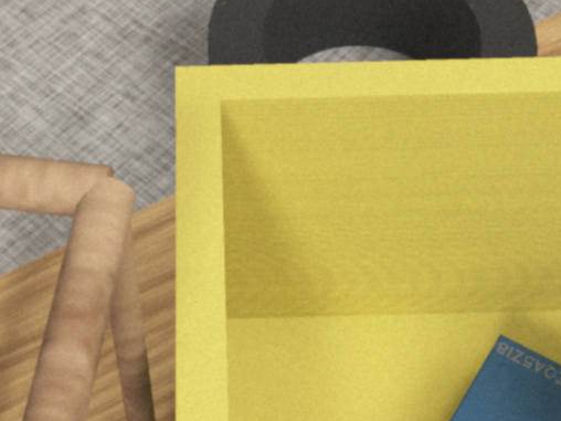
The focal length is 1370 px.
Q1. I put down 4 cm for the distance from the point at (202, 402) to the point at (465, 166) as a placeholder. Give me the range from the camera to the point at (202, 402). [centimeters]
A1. 31.6 cm

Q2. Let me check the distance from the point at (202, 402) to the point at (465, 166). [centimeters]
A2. 12.2 cm

